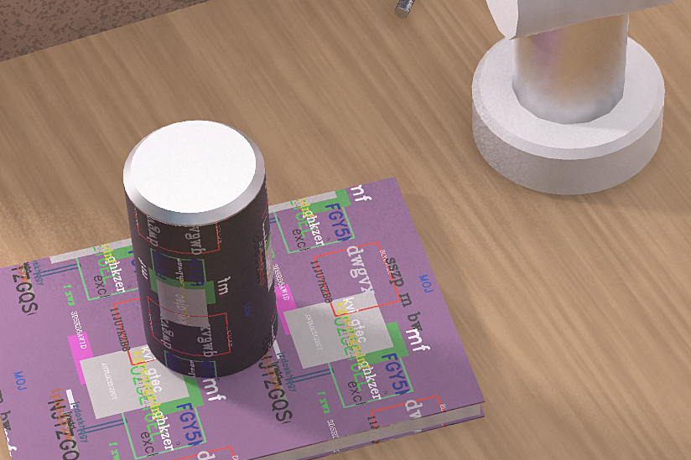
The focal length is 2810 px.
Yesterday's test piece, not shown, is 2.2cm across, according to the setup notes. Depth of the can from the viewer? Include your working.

True size ≈ 6.5 cm
Edge pixels: (133, 255), (271, 243)
Size in the image = √((271 − 133)² + (255 − 243)²) = 139 px
Distance from the camera = focal length × true size / size in the image = 2810 × 6.5 / 139 = 131.4 cm
